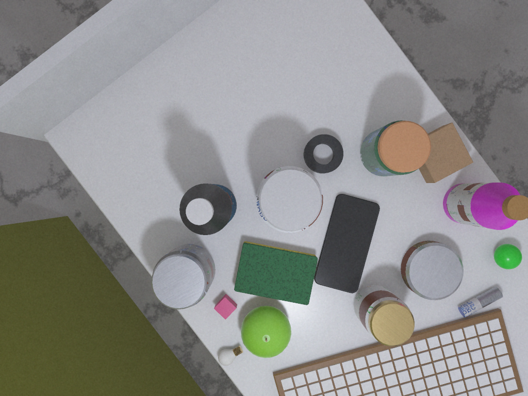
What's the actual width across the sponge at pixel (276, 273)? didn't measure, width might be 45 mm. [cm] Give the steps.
Distance from the camera ≈ 72.6 cm
Opposite edges: (271, 298), (280, 248)
Size in pixels = √((280 − 271)² + (298 − 248)²) = 51 px
Focal length ≈ 490 px
Real size = distance from the camera × size in pixels ÷ focal length = 72.6 × 51 ÷ 490 = 7.6 cm
